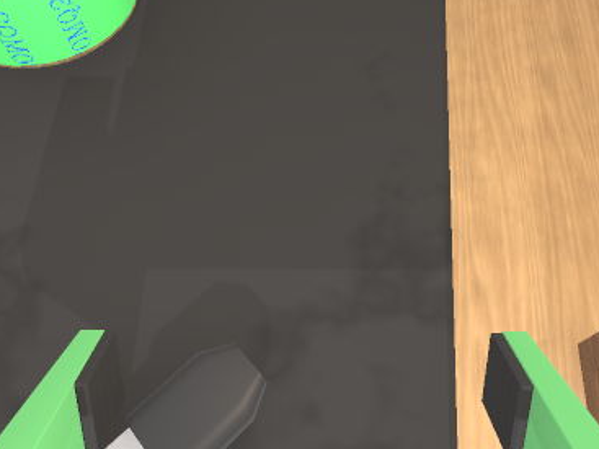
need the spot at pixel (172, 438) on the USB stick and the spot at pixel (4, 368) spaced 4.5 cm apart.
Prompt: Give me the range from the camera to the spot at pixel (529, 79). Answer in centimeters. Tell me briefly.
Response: Roughly 100.8 cm.

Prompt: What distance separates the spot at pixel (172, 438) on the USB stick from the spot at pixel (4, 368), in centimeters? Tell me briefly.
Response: Roughly 4.1 cm.

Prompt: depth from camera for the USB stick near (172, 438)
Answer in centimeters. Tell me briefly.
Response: 9.3 cm or so.

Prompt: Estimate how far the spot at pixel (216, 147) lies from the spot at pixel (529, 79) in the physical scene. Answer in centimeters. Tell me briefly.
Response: Around 102.7 cm.

